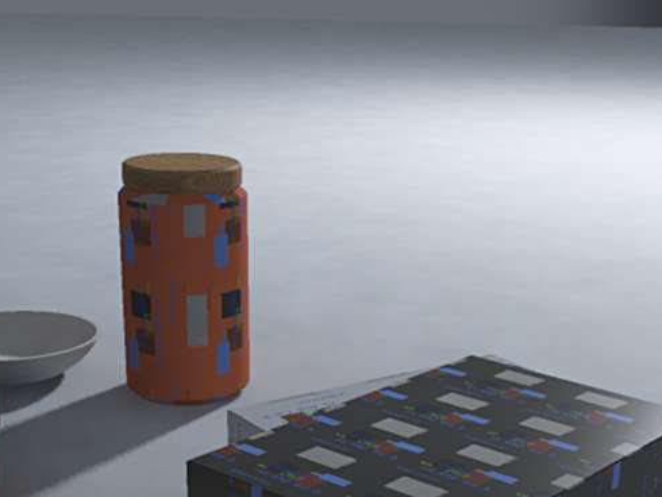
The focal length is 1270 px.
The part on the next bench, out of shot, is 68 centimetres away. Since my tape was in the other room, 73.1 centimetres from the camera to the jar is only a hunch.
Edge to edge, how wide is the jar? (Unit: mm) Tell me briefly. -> roughly 79 mm
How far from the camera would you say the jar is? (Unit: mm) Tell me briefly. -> Around 787 mm.
